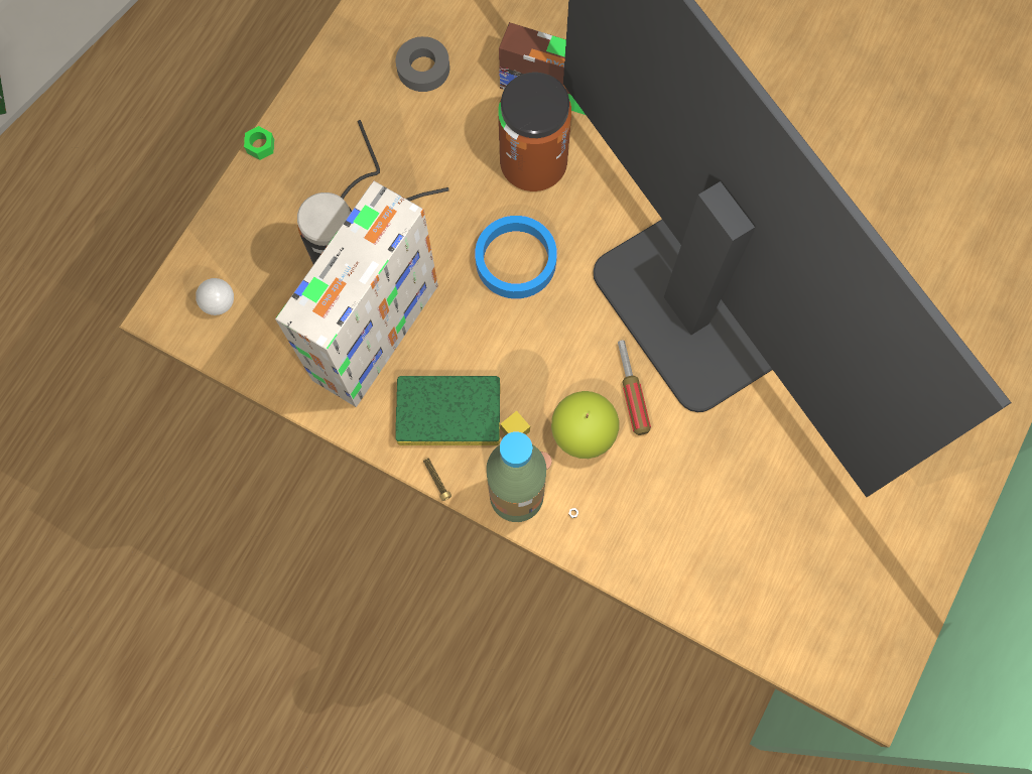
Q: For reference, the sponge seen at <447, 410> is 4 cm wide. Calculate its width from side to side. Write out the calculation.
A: Physical size: about 4.0 cm, as given
There's nothing to calculate: the width is 4.0 cm.
